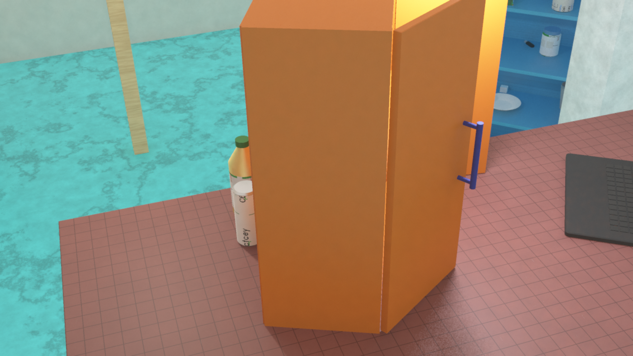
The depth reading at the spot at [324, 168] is 112 centimeters.
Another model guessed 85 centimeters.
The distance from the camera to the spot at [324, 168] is 112 centimeters.
